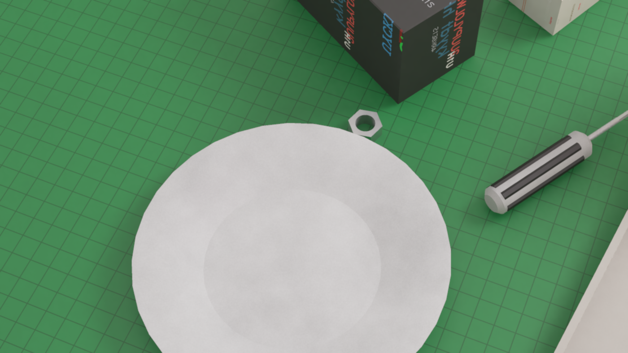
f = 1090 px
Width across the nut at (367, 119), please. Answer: Around 21 millimetres.
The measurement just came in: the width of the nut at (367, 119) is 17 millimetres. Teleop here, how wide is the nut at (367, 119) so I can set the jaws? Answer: 17 millimetres.
